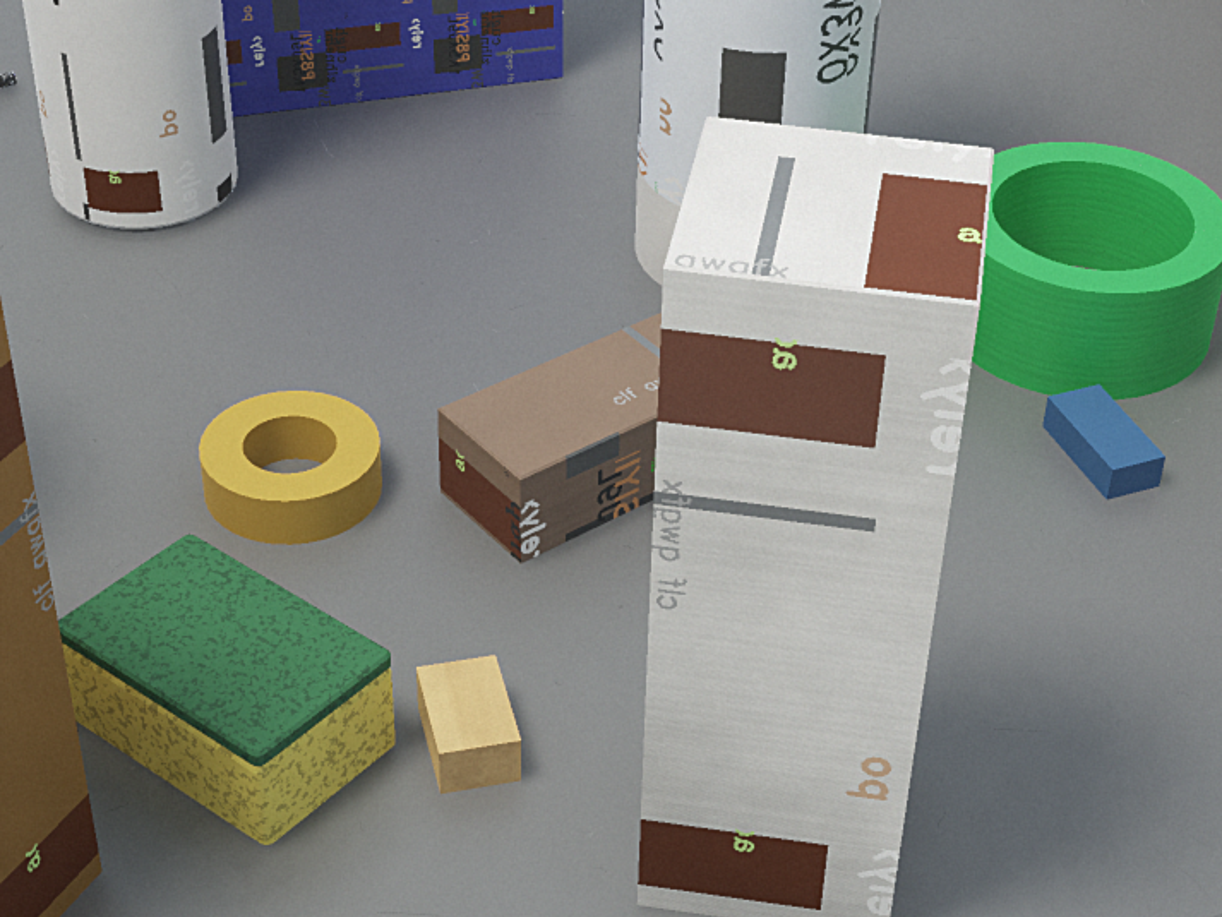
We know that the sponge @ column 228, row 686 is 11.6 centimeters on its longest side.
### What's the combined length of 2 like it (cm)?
23.2

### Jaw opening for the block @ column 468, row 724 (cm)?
3.3

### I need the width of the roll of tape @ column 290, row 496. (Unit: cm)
7.1

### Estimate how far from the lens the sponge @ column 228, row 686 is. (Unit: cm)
81.7

